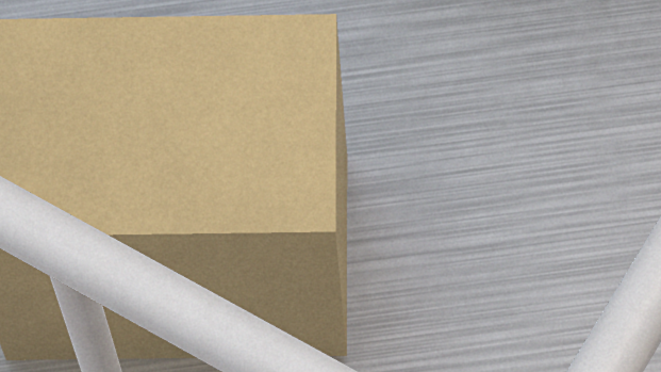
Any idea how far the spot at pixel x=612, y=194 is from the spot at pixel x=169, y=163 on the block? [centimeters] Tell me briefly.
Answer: About 7.9 cm, straight-line.
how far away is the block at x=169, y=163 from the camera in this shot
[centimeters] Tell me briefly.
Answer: 36.1 cm, roughly.
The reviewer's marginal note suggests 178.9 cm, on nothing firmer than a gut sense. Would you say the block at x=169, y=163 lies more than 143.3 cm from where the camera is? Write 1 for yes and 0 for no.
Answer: 0
